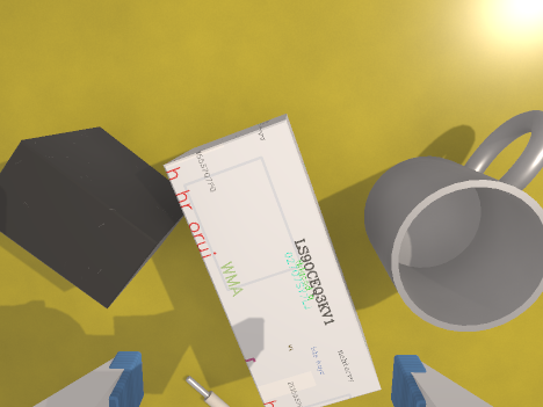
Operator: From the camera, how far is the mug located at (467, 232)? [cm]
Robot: Roughly 27.2 centimetres.
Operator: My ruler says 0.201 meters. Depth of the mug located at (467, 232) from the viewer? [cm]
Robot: Depth: 20.1 centimetres.
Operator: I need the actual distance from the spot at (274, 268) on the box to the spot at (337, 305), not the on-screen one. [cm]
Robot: I get 2.5 centimetres.
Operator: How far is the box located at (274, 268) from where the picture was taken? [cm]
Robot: 15.9 centimetres.
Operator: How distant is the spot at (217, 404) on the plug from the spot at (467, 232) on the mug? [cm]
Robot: I get 13.8 centimetres.
